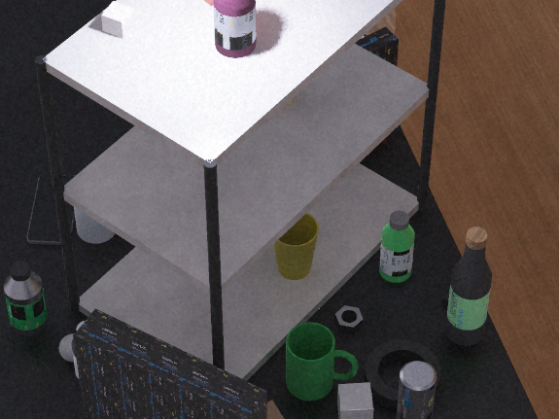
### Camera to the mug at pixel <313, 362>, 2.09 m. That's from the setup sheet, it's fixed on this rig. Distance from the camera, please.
2.09 m

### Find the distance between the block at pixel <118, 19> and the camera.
1.92 m

